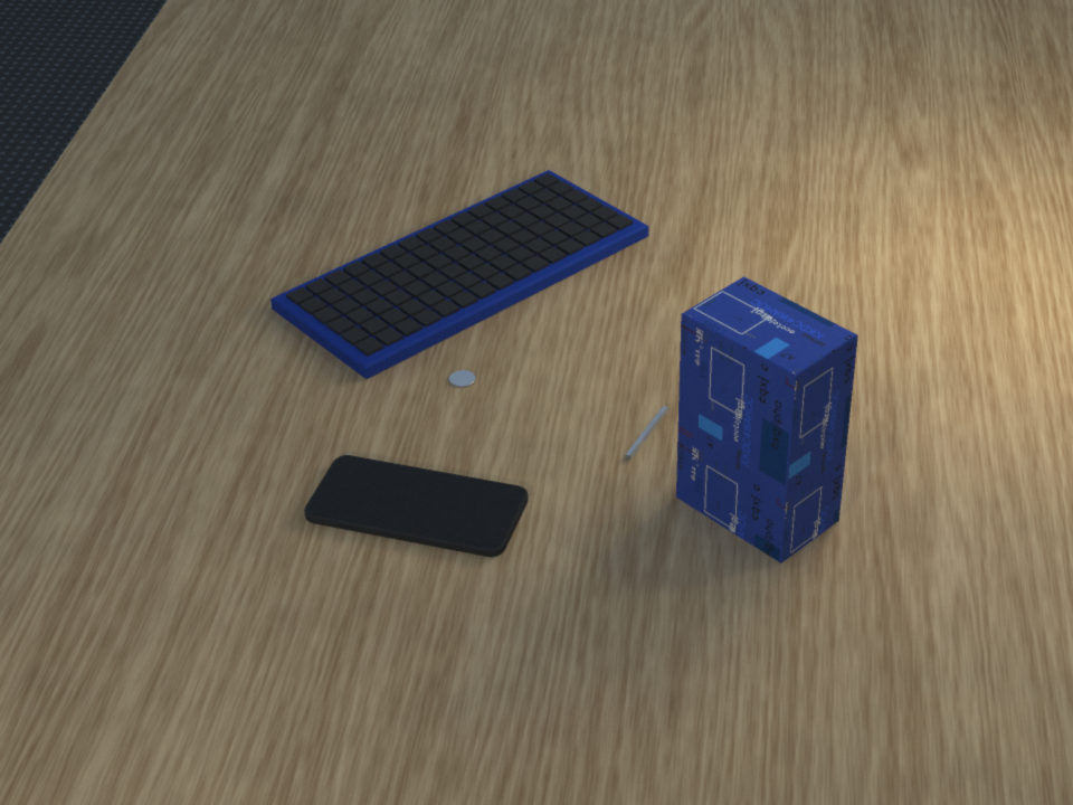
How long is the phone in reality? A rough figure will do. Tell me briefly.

The longest visible dimension of the phone is 15cm.

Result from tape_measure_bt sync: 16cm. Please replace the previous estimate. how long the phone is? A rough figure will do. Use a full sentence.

The span of the phone along its longest direction is 16cm.

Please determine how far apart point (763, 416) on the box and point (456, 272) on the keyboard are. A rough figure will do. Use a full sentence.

In the real scene, point (763, 416) on the box and point (456, 272) on the keyboard are separated by 44cm, point to point.

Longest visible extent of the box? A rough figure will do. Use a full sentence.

The true length of the box, not its pixel size, is 19cm.

